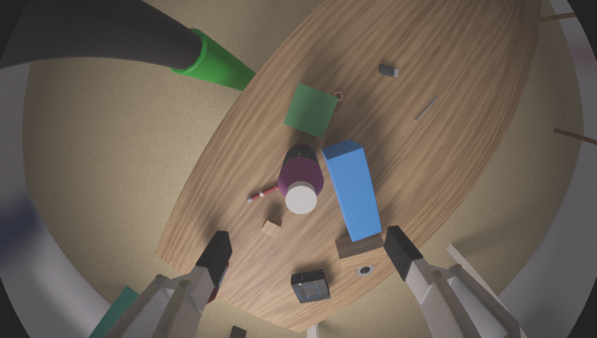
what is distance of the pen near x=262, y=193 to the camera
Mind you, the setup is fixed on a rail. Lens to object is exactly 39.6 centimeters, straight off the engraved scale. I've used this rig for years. Depth: 39.6 centimeters.
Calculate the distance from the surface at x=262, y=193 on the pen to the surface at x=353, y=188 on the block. 18.4 centimeters
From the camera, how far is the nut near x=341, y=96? The camera is 34.1 centimeters from the nut near x=341, y=96.
